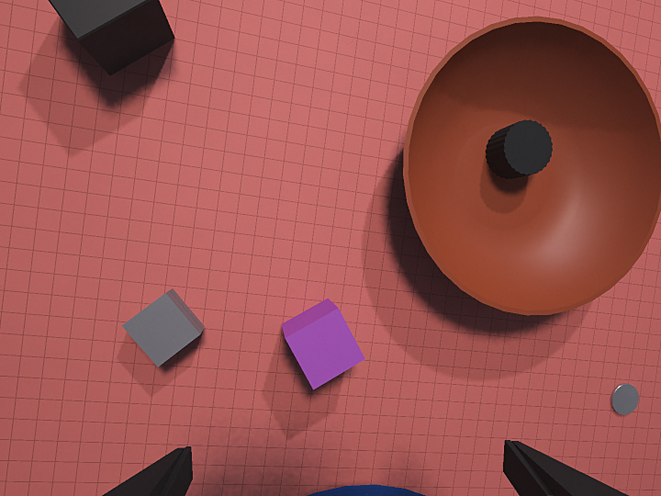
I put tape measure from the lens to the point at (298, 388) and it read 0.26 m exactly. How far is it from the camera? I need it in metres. 0.26 m
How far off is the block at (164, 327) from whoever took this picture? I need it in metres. about 0.225 m
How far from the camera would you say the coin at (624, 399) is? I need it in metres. about 0.304 m
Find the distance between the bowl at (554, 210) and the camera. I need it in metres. about 0.284 m
